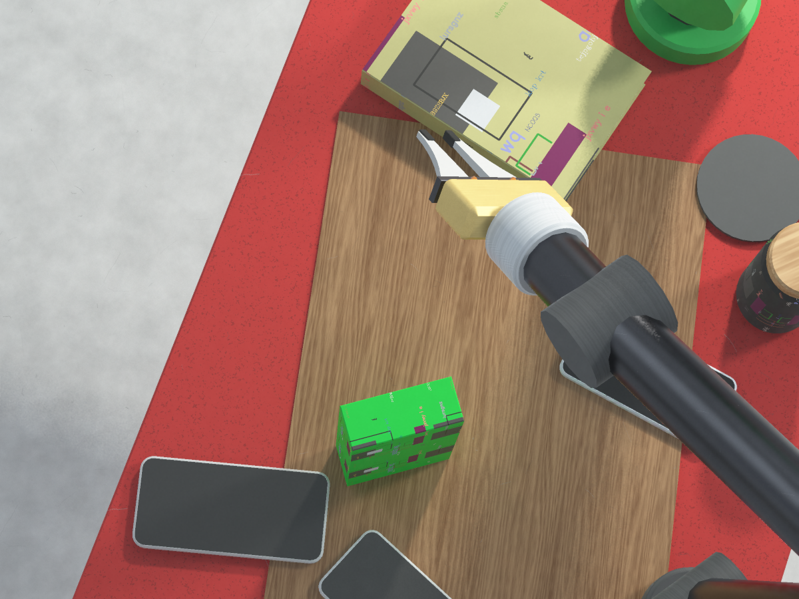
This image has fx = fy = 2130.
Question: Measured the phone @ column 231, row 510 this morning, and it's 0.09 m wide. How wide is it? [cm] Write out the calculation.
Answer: Physical size = 9.0 cm (your figure)
Answer: 9.0 cm
